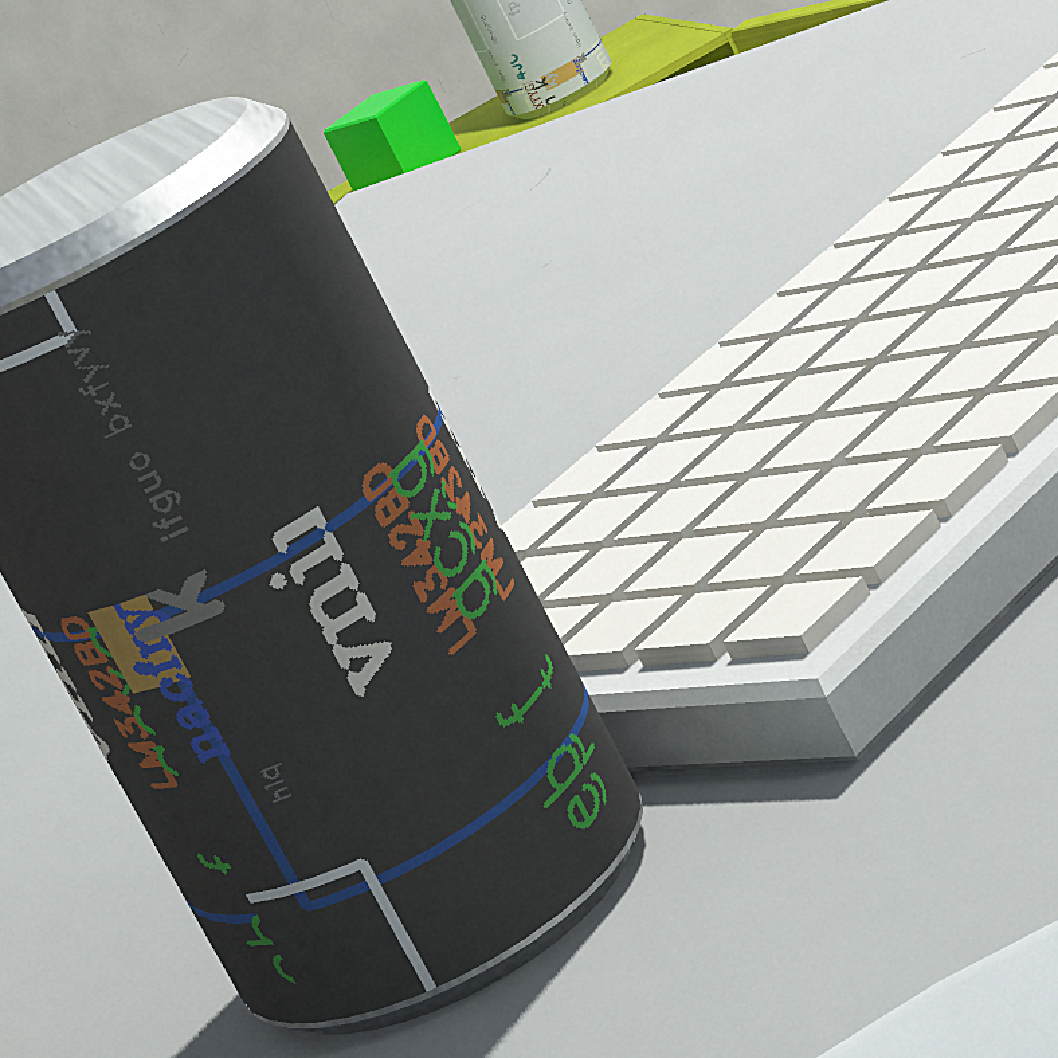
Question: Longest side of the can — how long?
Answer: 13.2 centimetres

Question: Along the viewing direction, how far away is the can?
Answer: 49.2 centimetres

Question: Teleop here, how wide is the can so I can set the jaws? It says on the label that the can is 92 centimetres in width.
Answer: 92 centimetres can't be right. It looks like about 6.4 centimetres.

